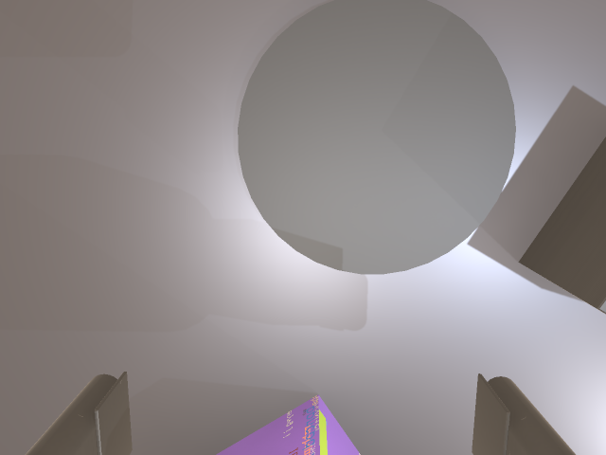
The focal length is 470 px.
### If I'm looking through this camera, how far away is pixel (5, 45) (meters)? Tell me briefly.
Maybe 0.147 meters.

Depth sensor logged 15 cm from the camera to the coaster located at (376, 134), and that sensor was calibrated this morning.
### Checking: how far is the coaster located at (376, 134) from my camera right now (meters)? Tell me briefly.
The answer is 0.15 meters.

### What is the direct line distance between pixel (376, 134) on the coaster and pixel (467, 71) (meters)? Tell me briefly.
It comes to 0.034 meters.

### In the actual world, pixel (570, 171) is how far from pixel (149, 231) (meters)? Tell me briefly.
Straight line: 0.143 meters.

